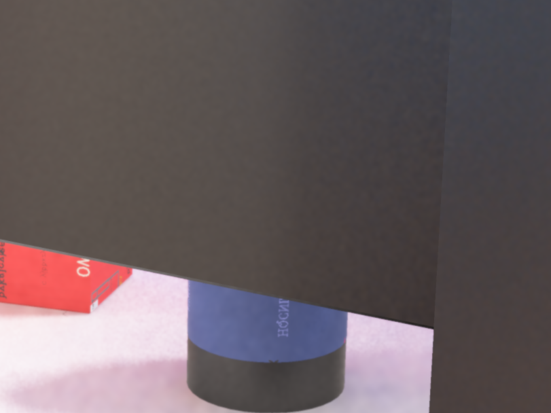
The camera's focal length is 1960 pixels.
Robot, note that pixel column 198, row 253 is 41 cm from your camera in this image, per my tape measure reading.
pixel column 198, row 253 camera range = 41 cm.
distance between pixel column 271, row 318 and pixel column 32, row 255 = 11.1 cm.
